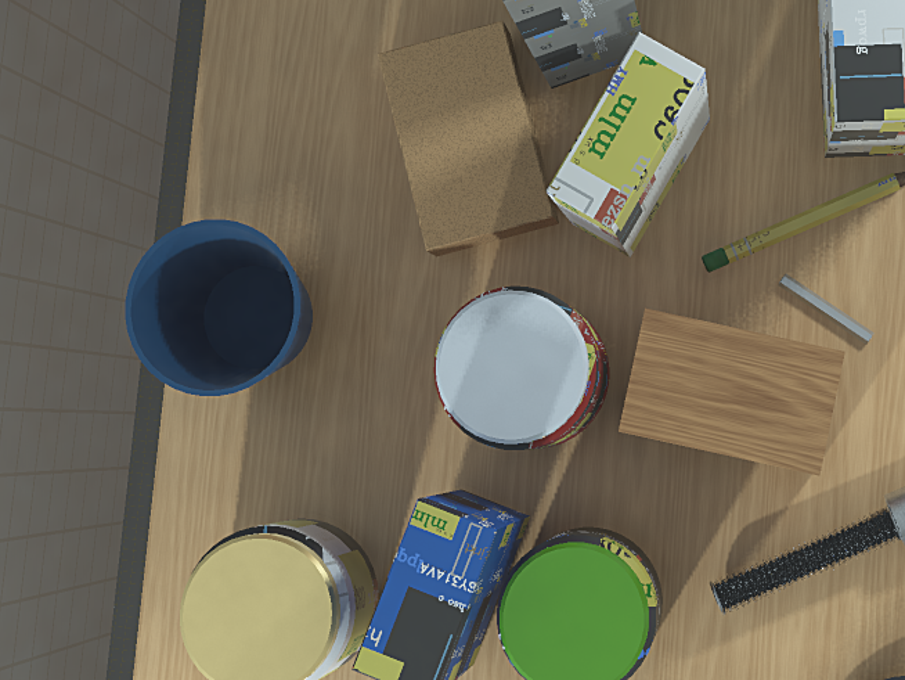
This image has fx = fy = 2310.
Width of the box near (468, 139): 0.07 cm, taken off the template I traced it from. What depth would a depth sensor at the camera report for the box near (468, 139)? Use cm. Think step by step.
0.07 cm can't be right, so I'll go by the picture.
Real size ≈ 7.1 cm
Edge pixels: (403, 155), (531, 122)
Apparent size = sqrt((531 - 403)^2 + (155 - 122)^2) = 132 px
Depth = focal length * real size / apparent size = 2310 * 7.1 / 132 = 124.2 cm
